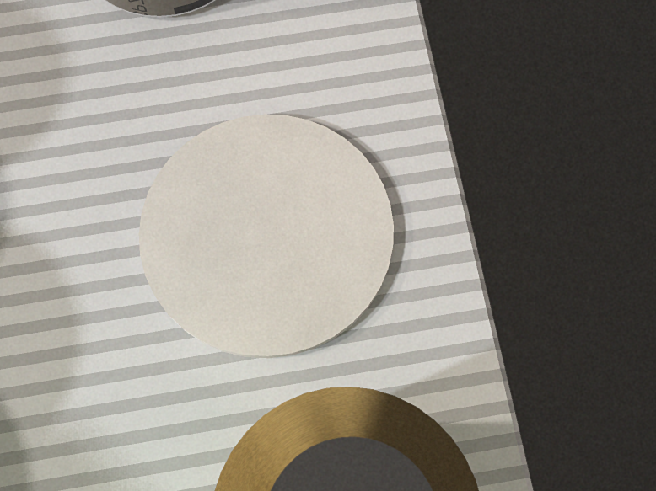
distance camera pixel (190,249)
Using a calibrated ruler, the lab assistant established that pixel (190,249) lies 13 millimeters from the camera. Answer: It looks closer to 285 millimeters, so I'd double-check that 13 millimeters.
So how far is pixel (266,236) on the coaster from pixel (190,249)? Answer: That's roughly 26 millimeters.
